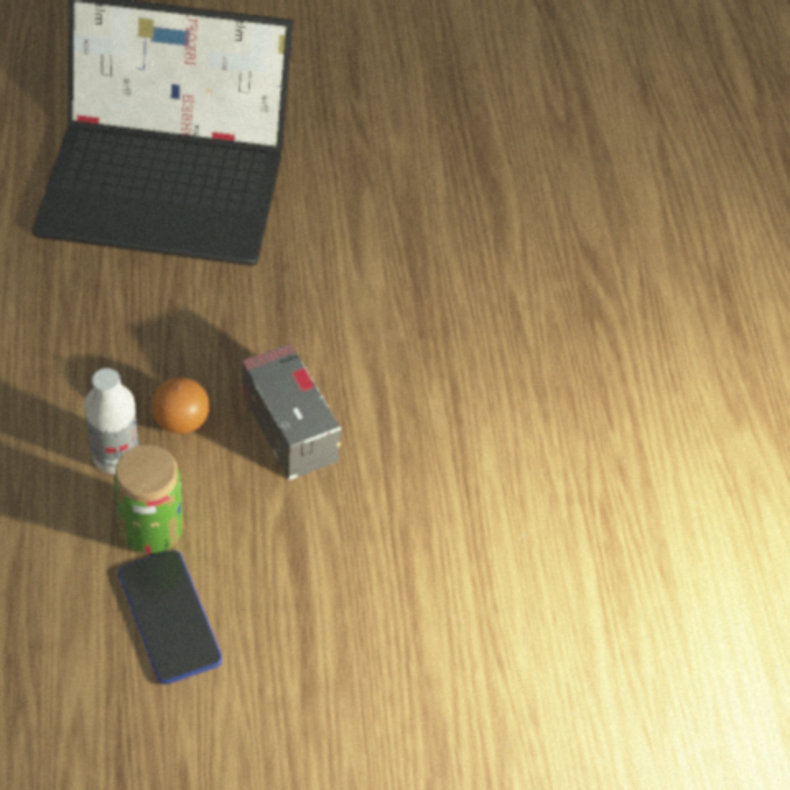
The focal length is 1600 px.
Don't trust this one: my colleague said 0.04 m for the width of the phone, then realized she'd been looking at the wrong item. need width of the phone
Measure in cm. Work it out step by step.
Depth ≈ 177.5 cm
Edge pixels: (138, 628), (201, 604)
Span in the image = √((201 − 138)² + (628 − 604)²) = 67 px
Actual span = depth × span in the image ÷ focal length = 177.5 × 67 ÷ 1600 = 7.4 cm
